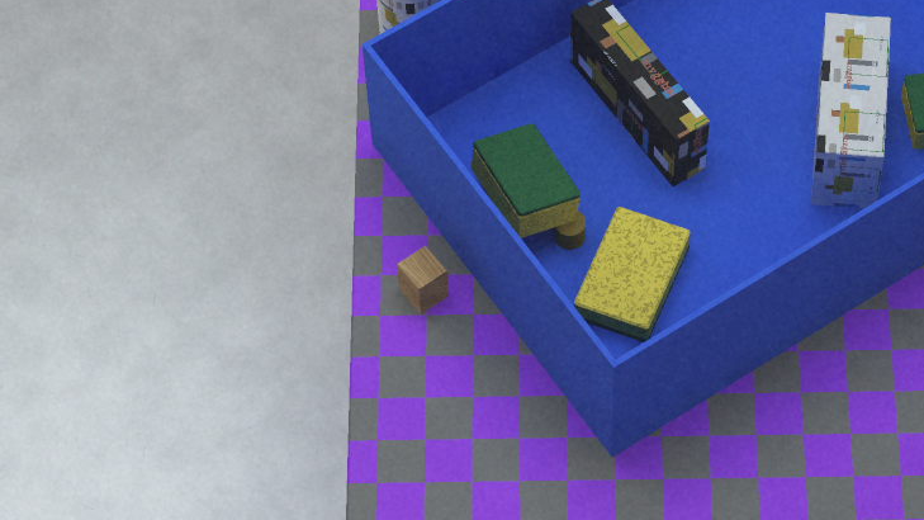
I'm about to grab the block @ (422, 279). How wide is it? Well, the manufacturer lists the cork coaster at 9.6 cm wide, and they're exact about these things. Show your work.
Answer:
Depth ~ 297.5 cm
Edges: (403, 292), (442, 266)
Apparent span = sqrt((442 - 403)**2 + (292 - 266)**2) = 47 px
Focal length ~ 3270 px
True span = depth * apparent span / focal length = 297.5 * 47 / 3270 = 4.3 cm
